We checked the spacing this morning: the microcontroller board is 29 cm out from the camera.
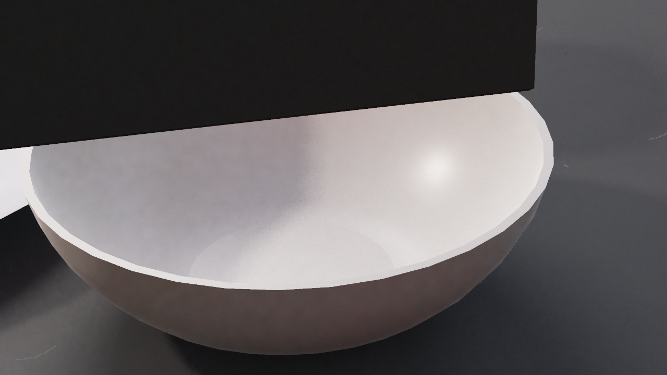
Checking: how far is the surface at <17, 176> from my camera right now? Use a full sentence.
The range from the camera to the surface at <17, 176> is 62.5 cm.
